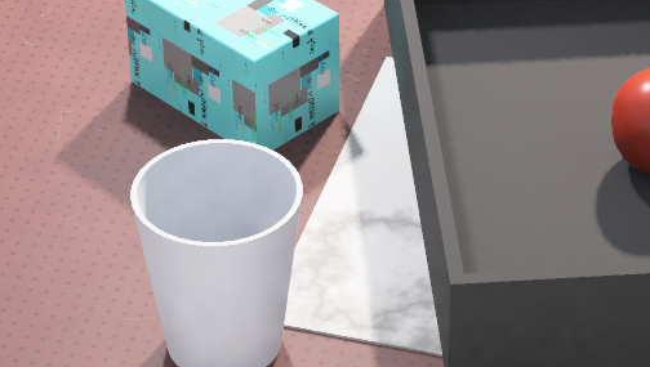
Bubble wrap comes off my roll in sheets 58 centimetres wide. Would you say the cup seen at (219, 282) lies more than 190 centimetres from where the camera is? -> no
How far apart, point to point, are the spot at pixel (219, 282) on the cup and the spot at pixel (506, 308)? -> Going straight from the spot at pixel (219, 282) on the cup to the spot at pixel (506, 308) covers 15 centimetres.
